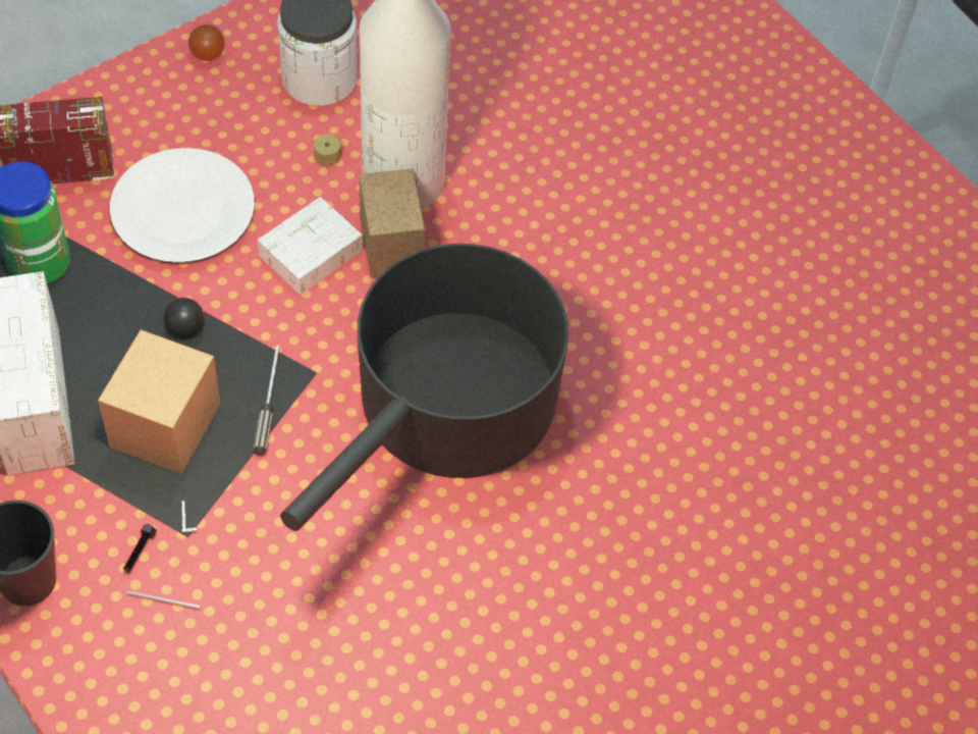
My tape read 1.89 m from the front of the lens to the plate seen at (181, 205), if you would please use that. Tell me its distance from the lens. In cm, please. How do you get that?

Distance = 189.0 cm (from the question)
So the depth is 189.0 cm.
